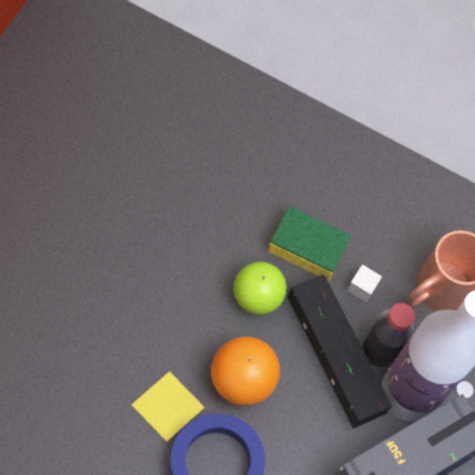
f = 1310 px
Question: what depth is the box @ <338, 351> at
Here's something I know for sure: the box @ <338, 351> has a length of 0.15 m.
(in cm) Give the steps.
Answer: Physical size ≈ 15.0 cm (from the question)
Endpoints: (305, 282), (373, 419)
Size in the image = √((373 − 305)² + (419 − 282)²) = 153 px
Depth = focal length × physical size ÷ size in the image = 1310 × 15.0 ÷ 153 = 128.4 cm
